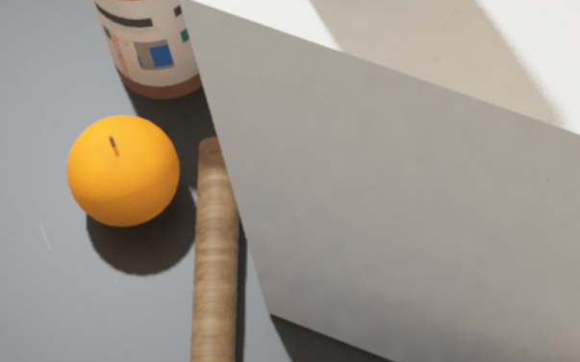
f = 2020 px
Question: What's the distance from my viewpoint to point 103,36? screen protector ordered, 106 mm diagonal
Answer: About 1256 mm from the camera.

